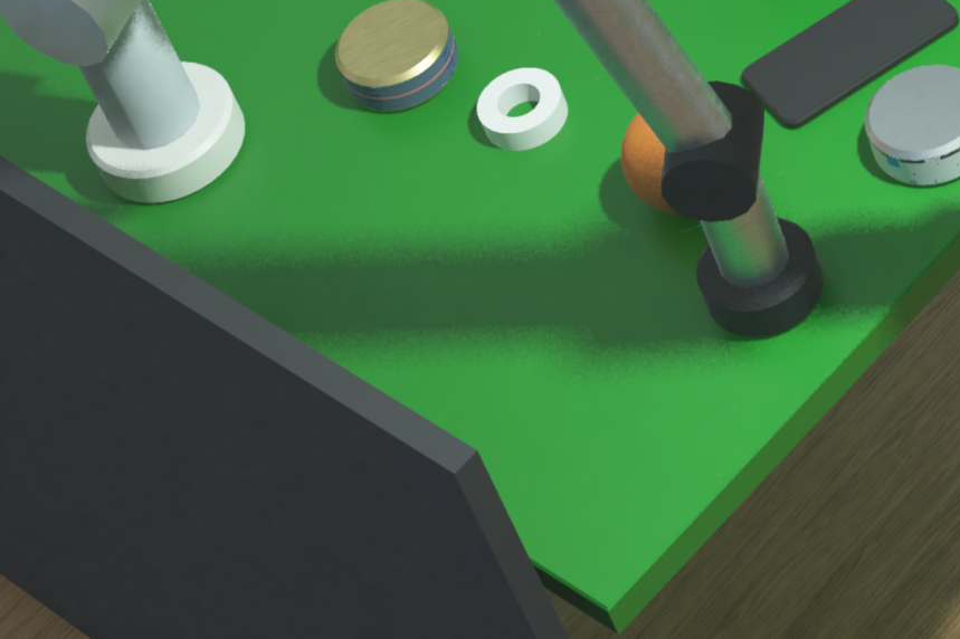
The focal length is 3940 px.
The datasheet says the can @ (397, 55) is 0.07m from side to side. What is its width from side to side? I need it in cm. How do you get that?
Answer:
True span: about 7.0 cm (from the question)
There's nothing to calculate: the width is 7.0 cm.
